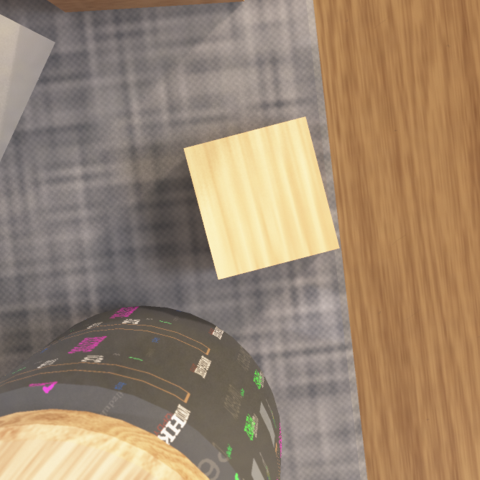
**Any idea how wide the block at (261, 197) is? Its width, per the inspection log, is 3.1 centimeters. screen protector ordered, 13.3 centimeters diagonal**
3.1 centimeters

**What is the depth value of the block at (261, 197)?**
The depth is 28.1 centimeters.

